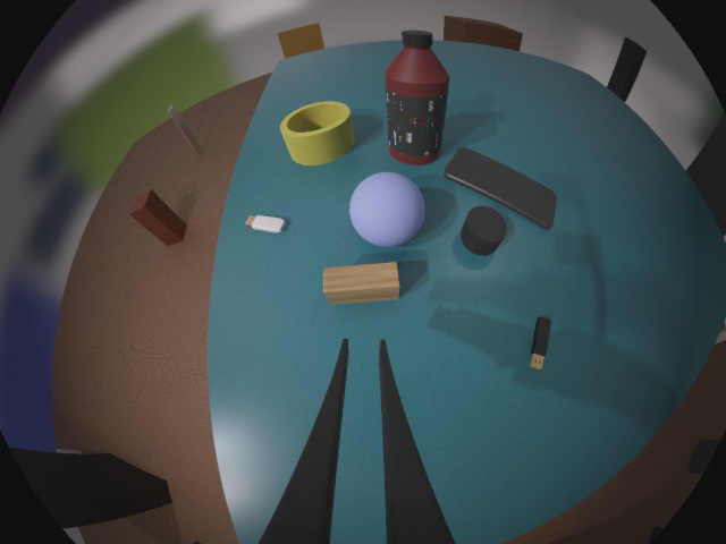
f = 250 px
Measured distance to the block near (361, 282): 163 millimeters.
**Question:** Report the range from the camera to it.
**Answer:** The answer is 163 millimeters.

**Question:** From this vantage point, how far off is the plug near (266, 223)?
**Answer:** Depth: 221 millimeters.

